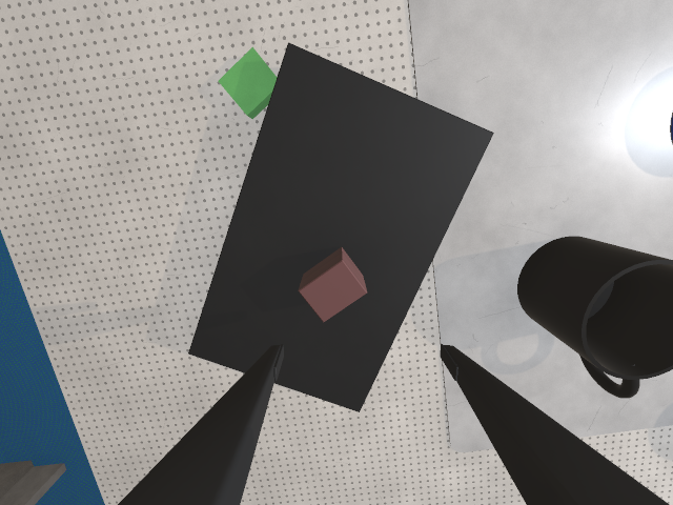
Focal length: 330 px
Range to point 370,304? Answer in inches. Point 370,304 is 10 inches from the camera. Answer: 10 inches
